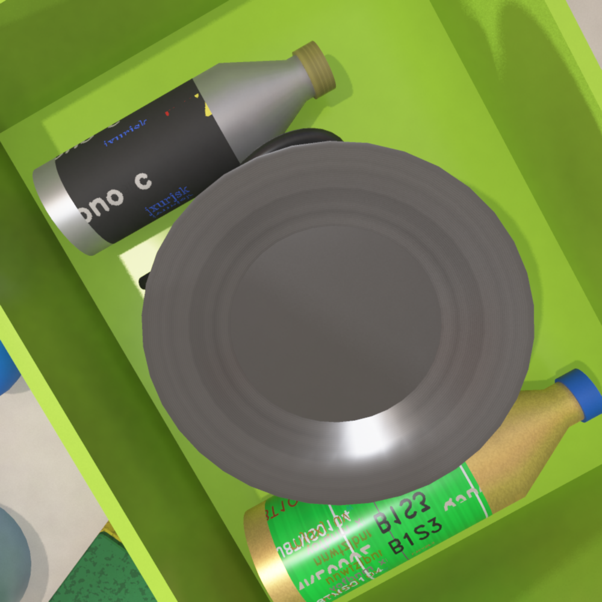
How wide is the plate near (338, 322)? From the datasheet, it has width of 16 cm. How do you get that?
Physical size ~ 16.0 cm (given)
No estimate is needed, so the answer is 16.0 cm.
